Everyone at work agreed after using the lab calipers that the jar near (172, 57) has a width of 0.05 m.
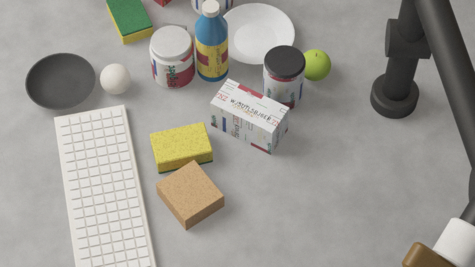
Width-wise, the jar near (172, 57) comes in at 0.05 m.
